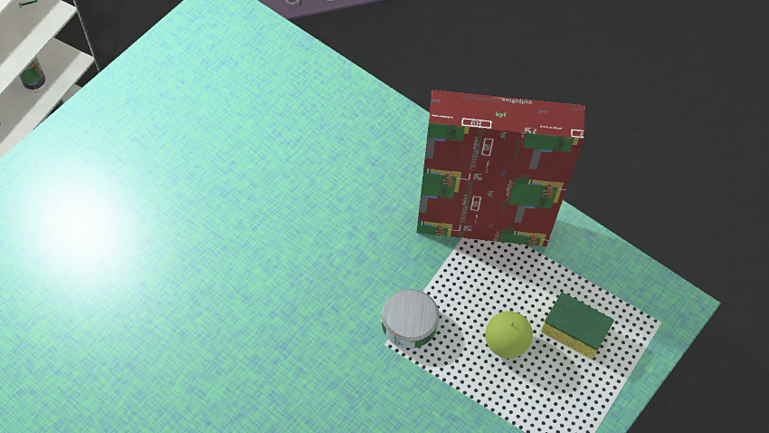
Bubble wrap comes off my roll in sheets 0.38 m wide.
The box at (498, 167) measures 0.2 m across.
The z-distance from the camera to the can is 1.49 m.
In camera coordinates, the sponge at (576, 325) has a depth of 1.49 m.
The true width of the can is 0.08 m.
